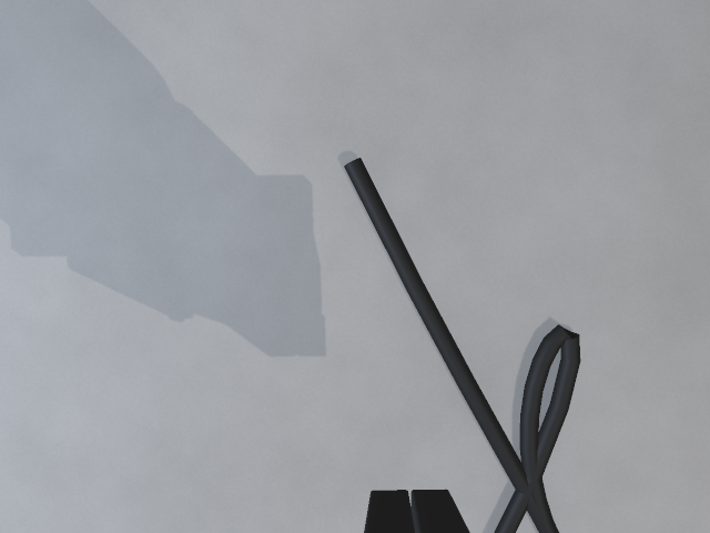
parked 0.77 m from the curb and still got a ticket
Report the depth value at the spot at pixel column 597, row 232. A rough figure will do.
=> roughly 0.19 m
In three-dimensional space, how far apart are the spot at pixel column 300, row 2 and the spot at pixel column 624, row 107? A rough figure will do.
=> roughly 0.12 m
